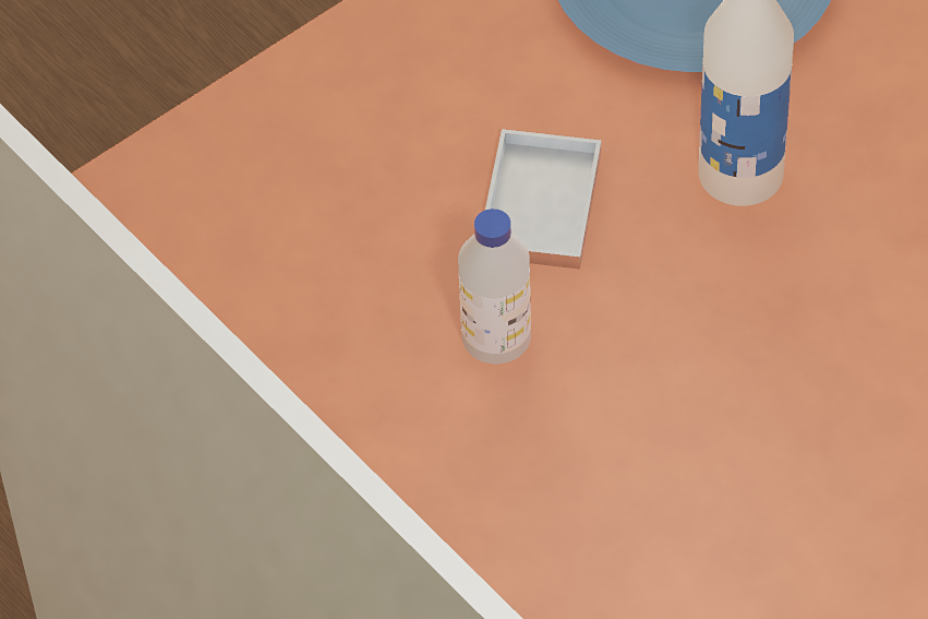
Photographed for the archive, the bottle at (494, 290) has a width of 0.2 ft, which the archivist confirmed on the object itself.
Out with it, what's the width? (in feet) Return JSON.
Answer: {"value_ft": 0.2}
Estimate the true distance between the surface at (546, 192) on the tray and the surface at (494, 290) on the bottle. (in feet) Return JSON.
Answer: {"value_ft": 0.7}
